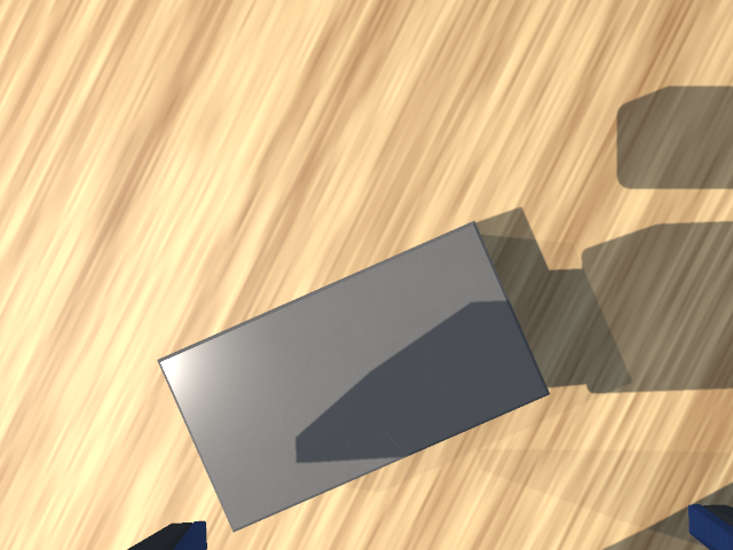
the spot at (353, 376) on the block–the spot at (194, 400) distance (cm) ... 4
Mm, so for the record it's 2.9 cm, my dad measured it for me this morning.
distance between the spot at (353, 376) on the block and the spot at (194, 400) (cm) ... 2.9
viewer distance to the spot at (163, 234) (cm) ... 14.3
